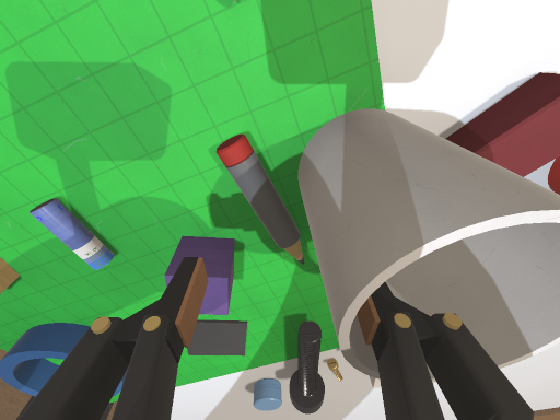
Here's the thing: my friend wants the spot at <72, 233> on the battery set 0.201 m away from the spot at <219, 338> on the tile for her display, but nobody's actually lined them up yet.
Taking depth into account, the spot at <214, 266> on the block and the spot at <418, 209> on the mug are 0.122 m apart.
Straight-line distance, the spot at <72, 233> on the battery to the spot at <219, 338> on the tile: 0.154 m.
